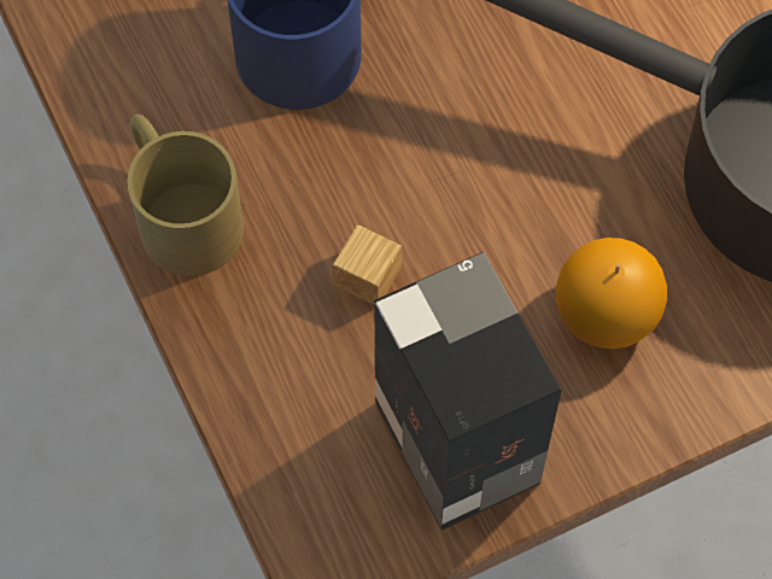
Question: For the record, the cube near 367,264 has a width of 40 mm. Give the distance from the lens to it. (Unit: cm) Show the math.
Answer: Actual size ≈ 4.0 cm (as stated)
Edges: (340, 251), (393, 278)
Size in pixels = √((393 - 340)² + (278 - 251)²) = 59 px
Focal length ≈ 1990 px
Depth = focal length × actual size / size in pixels = 1990 × 4.0 / 59 = 134.9 cm
